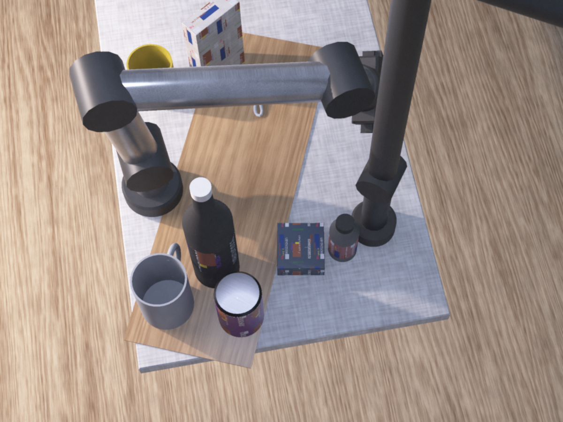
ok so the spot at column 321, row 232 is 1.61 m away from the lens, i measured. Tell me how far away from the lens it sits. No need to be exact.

1.61 m

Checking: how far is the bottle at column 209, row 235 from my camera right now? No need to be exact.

1.42 m

